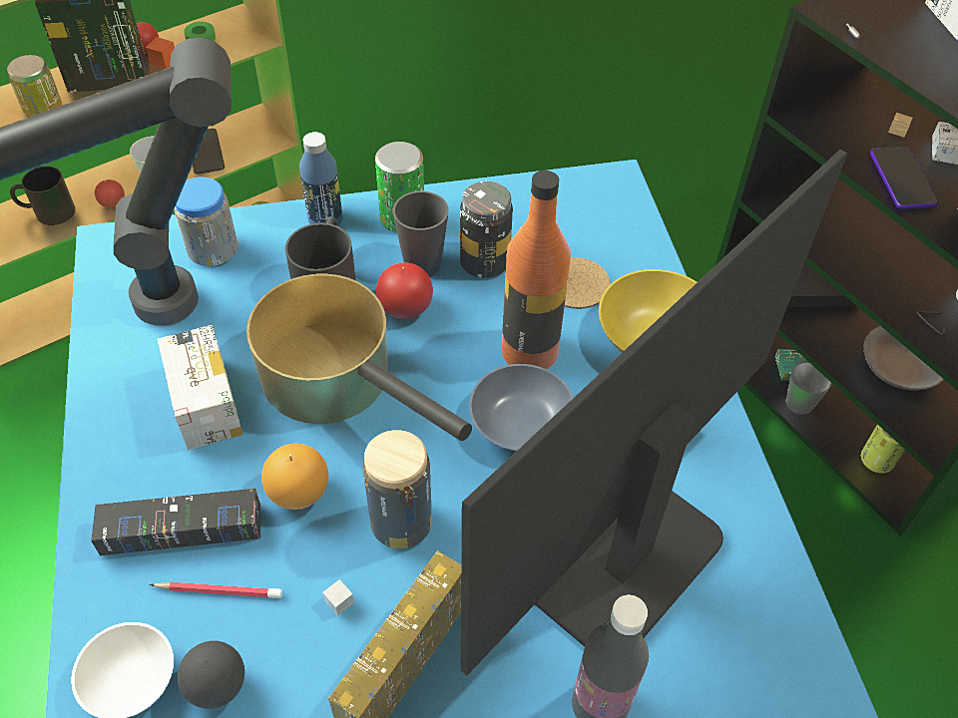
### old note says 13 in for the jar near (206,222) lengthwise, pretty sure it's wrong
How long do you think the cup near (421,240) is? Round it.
4 in

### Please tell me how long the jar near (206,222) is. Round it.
5 in

